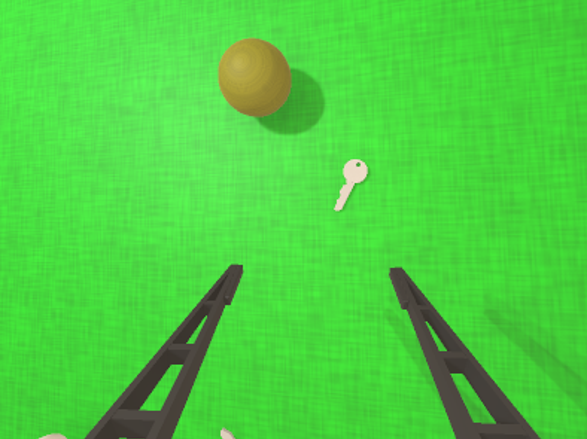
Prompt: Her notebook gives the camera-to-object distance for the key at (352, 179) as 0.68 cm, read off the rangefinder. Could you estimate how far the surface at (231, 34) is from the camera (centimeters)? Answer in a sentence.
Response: The depth is 26.7 cm.

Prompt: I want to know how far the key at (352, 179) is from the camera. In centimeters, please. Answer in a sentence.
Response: About 24.1 cm, going by the photo. Is 0.68 cm a typo?

